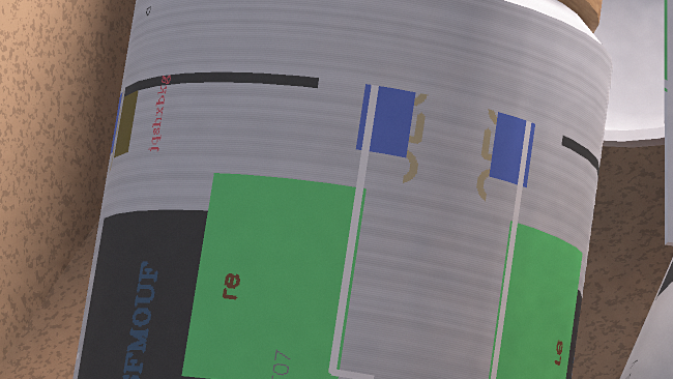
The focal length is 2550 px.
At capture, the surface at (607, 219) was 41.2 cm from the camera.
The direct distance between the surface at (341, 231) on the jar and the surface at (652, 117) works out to 11 cm.
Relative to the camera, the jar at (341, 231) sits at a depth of 28.5 cm.
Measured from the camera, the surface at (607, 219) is 41.2 cm away.
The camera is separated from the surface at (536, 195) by 29.6 cm.
